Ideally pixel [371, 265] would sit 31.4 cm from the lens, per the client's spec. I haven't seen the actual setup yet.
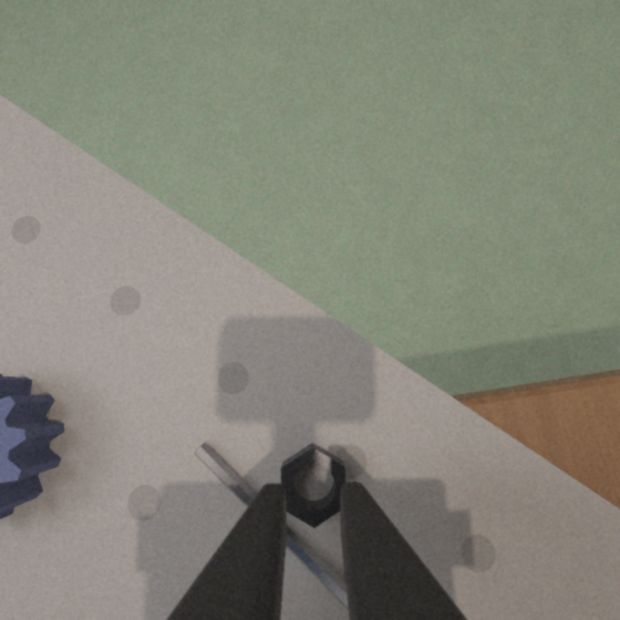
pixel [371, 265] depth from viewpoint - 90 cm
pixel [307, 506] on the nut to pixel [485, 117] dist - 112.7 cm
